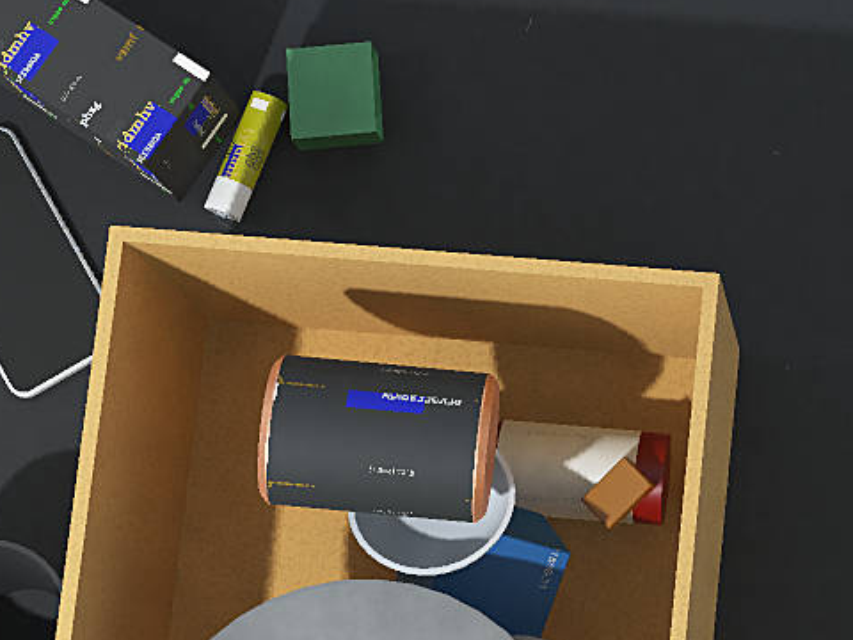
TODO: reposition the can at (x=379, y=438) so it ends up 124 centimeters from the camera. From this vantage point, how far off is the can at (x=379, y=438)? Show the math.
True size ≈ 7.3 cm
Edges: (371, 513), (384, 364)
Size in the image = √((384 − 371)² + (513 − 364)²) = 150 px
Focal length ≈ 3520 px
Distance = focal length × true size ÷ size in the image = 3520 × 7.3 ÷ 150 = 171.3 cm
